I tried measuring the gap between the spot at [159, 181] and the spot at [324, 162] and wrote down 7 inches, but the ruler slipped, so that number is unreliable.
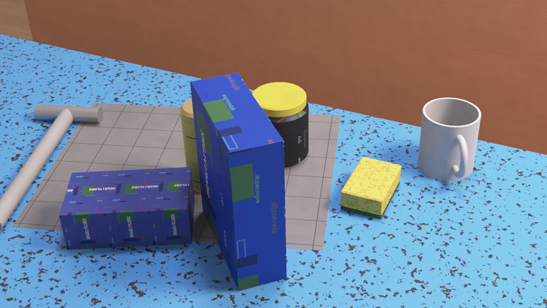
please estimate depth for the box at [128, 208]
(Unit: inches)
38.6 inches.
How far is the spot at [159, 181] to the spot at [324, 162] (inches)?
10.6 inches.
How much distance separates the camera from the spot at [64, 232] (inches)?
38.9 inches.
